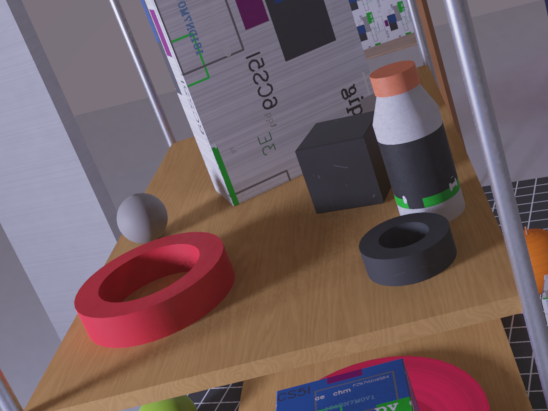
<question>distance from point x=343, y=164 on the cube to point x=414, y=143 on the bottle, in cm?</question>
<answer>about 8.7 cm</answer>
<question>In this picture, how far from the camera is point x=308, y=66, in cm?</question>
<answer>about 68.3 cm</answer>
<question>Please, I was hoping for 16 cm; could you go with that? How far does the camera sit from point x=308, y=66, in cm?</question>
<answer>about 68.3 cm</answer>
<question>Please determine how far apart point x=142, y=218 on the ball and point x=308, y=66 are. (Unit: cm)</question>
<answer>about 19 cm</answer>
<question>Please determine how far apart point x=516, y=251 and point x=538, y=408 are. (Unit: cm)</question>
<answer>about 41.8 cm</answer>
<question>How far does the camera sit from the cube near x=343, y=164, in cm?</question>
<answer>about 59.1 cm</answer>
